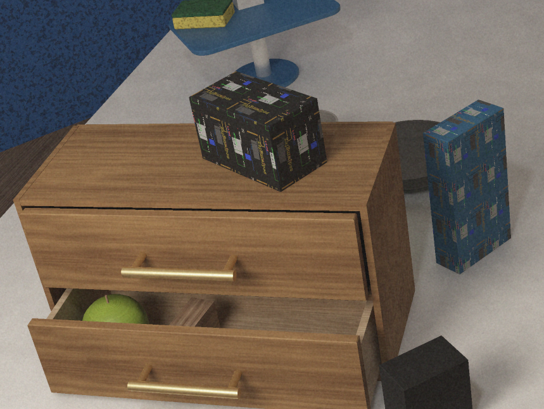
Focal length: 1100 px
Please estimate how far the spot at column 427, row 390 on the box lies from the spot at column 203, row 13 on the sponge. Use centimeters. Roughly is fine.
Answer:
87 cm
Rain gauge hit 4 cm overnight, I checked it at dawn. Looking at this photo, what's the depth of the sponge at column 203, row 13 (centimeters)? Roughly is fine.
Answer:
172 cm
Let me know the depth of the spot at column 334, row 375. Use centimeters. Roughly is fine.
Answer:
109 cm
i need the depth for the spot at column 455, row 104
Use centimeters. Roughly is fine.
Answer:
164 cm
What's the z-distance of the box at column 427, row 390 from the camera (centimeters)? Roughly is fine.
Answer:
104 cm
